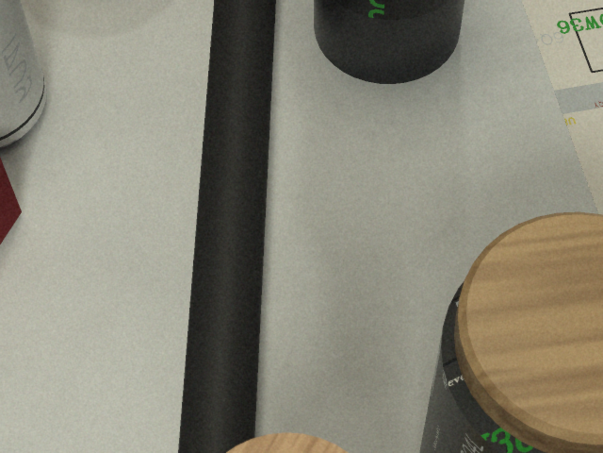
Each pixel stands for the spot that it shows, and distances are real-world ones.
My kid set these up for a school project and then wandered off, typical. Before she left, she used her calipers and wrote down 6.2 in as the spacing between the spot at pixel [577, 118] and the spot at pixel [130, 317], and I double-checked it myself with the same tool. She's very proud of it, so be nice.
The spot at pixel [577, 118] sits 16.5 in from the camera.
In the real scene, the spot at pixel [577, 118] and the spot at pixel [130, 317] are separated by 6.2 in, point to point.
